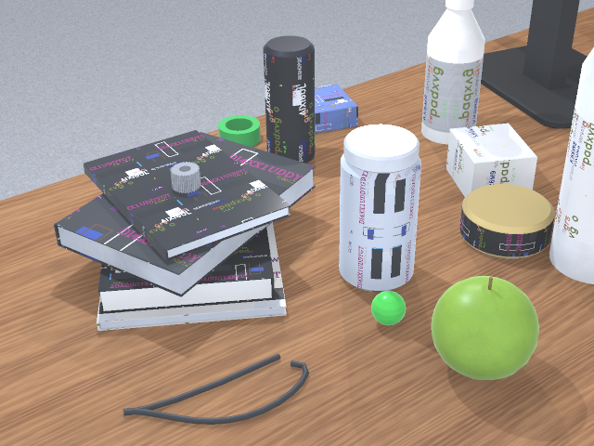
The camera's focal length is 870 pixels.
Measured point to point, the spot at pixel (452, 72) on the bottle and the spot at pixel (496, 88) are 17.5 cm apart.
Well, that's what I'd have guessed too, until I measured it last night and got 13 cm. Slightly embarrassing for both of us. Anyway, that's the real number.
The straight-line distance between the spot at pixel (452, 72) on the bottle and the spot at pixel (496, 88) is 13 cm.
